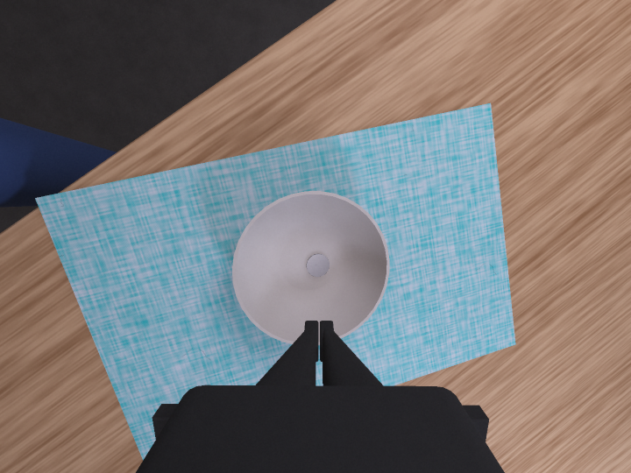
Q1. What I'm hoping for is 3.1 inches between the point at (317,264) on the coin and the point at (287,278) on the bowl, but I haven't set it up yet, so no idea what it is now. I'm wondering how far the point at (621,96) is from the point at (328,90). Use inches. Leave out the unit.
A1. 14.8

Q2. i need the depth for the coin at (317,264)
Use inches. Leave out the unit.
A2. 11.5

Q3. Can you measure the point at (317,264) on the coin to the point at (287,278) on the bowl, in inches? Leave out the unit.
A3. 1.4

